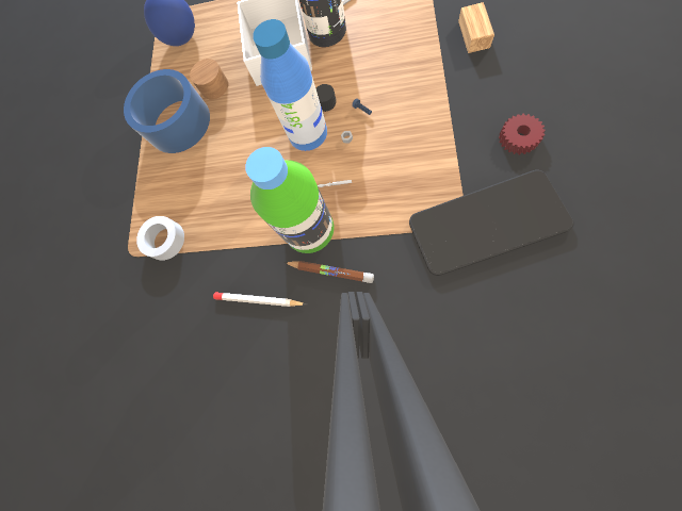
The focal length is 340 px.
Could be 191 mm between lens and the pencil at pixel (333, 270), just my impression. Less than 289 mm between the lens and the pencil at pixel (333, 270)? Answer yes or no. no
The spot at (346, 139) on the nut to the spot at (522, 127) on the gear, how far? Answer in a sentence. They're about 197 mm apart.
